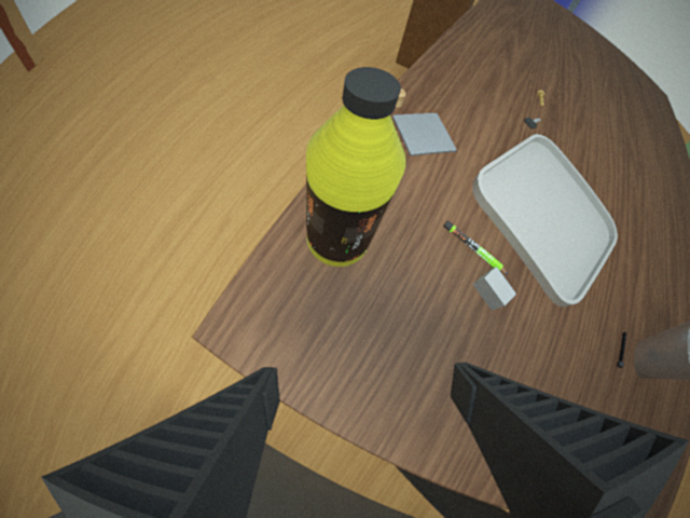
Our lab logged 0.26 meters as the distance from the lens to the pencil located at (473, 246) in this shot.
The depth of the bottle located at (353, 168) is 0.137 meters.
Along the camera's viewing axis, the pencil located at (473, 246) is 0.26 meters out.
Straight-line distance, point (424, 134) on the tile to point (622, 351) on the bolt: 0.323 meters.
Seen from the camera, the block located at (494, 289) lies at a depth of 0.233 meters.
